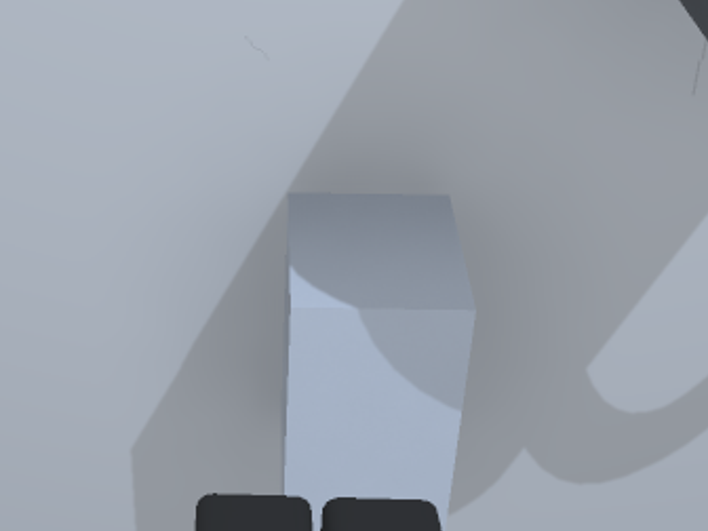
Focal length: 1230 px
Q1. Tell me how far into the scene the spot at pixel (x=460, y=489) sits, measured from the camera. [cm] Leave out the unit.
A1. 29.5

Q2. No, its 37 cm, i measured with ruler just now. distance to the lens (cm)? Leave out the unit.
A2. 37

